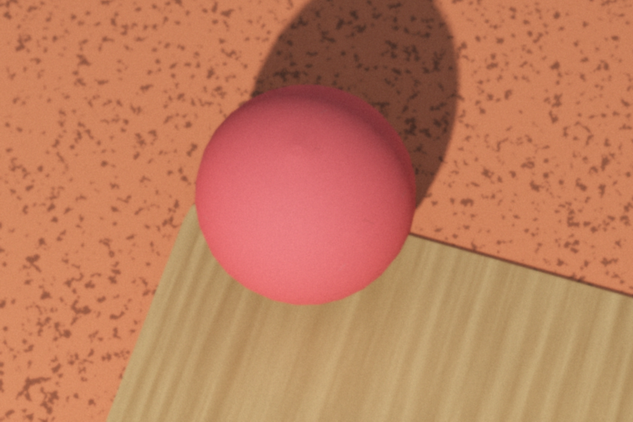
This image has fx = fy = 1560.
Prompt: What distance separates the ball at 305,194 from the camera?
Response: ~37.3 centimetres.

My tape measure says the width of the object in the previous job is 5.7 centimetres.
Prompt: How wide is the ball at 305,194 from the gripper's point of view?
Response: ~5.5 centimetres.

